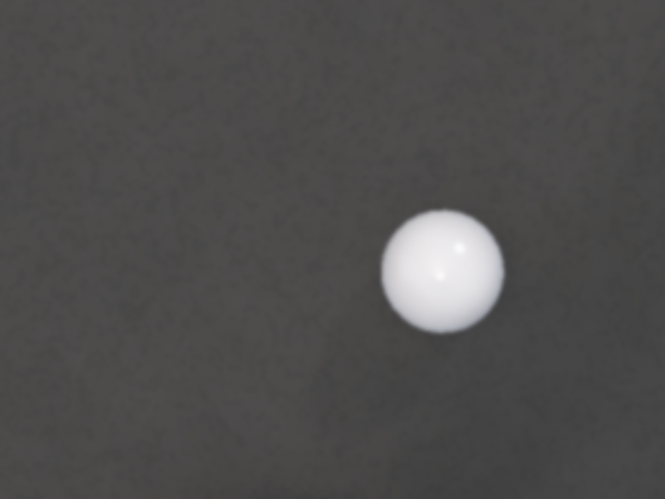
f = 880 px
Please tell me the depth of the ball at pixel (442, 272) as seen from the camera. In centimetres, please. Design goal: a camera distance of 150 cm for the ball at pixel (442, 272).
28.8 cm.
